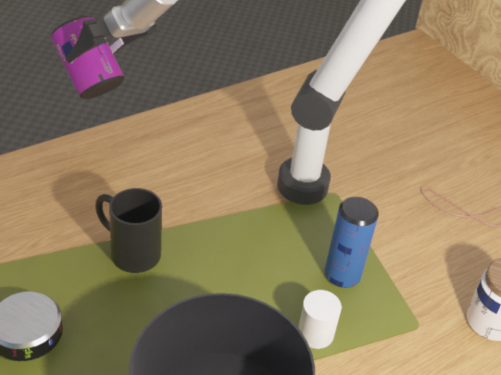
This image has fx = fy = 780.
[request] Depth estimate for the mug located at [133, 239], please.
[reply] 101.9 centimeters, roughly.
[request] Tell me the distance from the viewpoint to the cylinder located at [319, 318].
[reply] About 97.3 centimeters.
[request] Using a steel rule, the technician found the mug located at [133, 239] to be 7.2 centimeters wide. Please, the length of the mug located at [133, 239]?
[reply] 11.5 centimeters end to end.
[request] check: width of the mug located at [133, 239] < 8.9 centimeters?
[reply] yes
